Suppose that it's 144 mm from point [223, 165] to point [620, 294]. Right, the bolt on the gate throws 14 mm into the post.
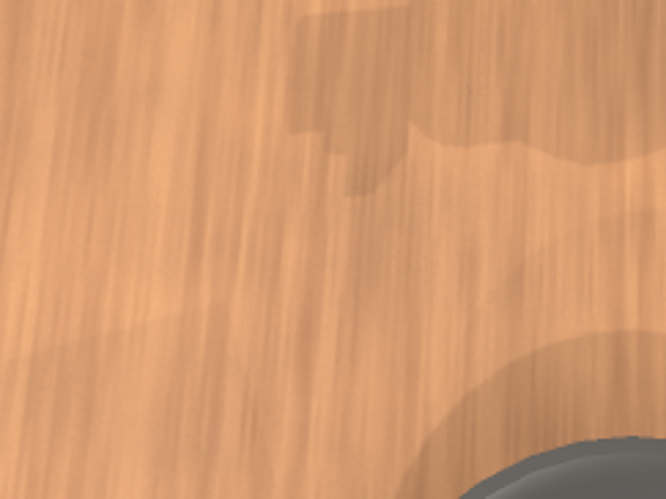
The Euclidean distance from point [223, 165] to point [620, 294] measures 144 mm.
